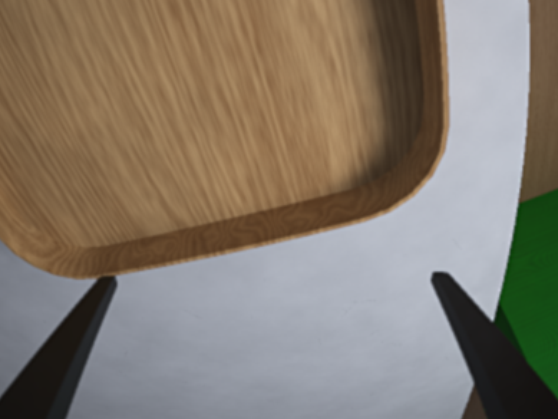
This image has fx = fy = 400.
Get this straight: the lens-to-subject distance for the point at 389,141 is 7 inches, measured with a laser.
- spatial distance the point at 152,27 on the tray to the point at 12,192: 5 inches.
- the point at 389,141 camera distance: 7 inches.
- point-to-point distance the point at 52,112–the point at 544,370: 39 inches.
